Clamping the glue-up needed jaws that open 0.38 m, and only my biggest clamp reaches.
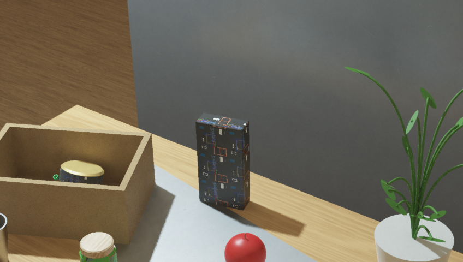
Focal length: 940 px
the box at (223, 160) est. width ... 0.1 m.
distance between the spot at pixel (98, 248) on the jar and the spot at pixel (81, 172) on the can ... 0.3 m.
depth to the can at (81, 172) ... 1.8 m.
